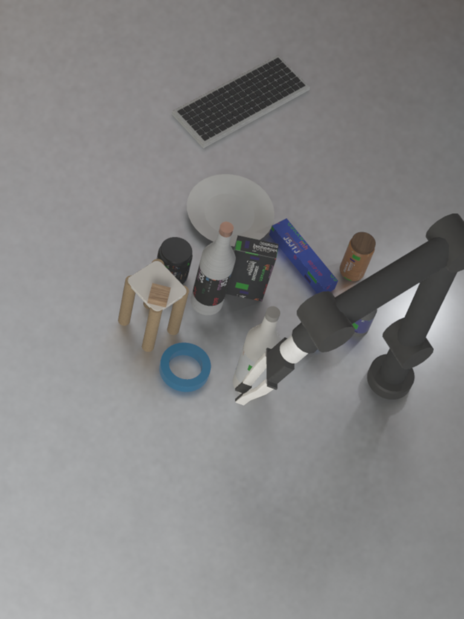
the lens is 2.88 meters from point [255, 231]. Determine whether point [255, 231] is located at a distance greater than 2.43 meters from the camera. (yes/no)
yes
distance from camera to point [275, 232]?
2.87 meters
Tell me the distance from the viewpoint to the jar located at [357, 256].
2.79 meters
